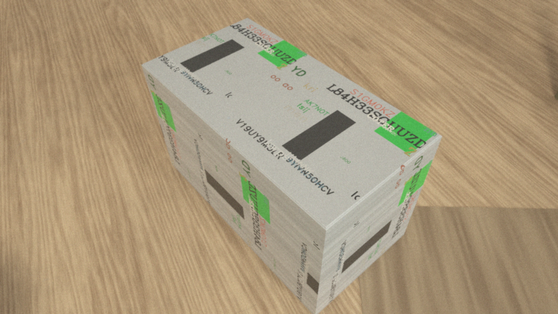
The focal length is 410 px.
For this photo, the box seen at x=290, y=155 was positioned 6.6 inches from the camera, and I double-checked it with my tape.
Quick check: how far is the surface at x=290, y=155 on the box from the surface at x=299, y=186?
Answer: 0.6 inches
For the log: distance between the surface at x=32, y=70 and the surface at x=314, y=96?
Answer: 10.8 inches
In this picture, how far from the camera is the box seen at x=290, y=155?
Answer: 6.6 inches
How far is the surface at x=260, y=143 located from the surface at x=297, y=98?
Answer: 1.3 inches
